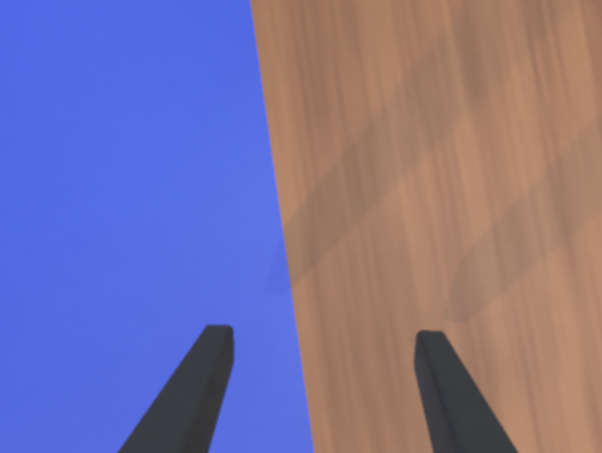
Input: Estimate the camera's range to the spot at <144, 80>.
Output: It's 137 millimeters away.
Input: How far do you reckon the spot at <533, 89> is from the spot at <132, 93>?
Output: Somewhere around 104 millimeters.
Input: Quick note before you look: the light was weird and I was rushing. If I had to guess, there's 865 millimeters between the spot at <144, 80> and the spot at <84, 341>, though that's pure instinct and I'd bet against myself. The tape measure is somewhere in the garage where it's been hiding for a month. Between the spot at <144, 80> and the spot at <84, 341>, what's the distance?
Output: Around 69 millimeters.
